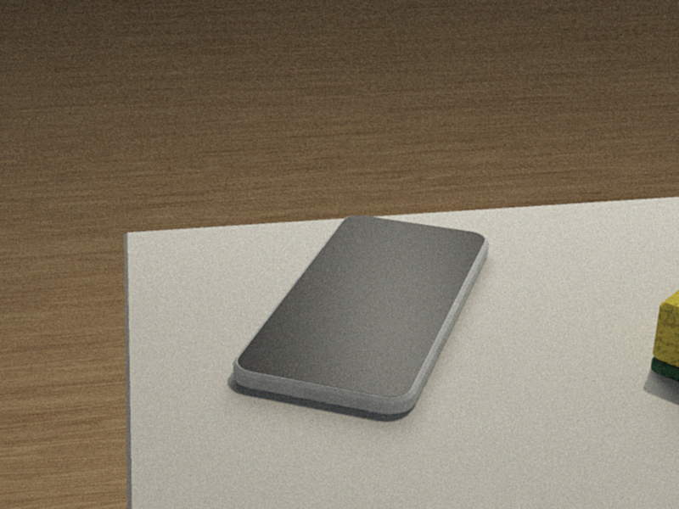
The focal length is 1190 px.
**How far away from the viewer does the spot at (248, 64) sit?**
~2811 mm

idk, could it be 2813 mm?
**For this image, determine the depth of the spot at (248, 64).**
~2811 mm

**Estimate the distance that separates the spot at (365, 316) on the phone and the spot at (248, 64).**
~2358 mm

